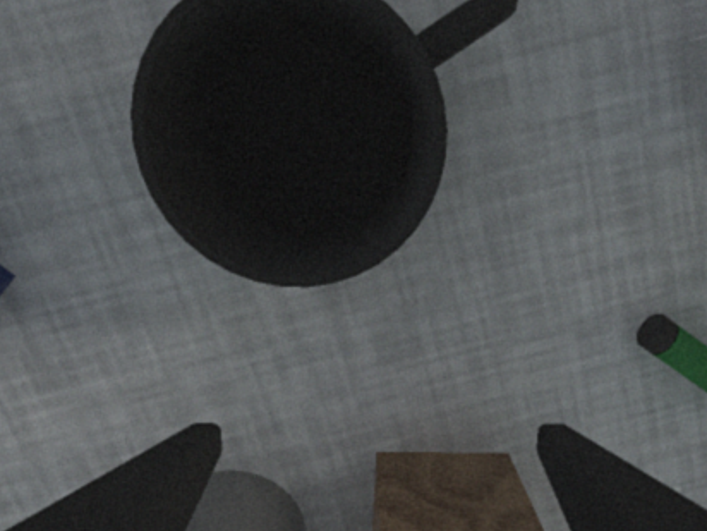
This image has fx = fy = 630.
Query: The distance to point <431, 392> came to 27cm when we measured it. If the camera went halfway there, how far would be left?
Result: 13.5cm
